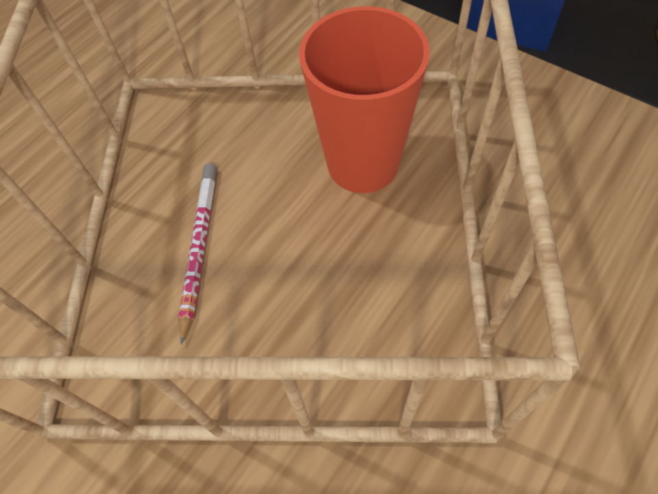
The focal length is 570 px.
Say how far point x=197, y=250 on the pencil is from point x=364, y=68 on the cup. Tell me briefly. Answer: About 146 mm.
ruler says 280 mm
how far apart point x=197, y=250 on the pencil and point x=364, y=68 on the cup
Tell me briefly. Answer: 280 mm, going by the figure you gave.
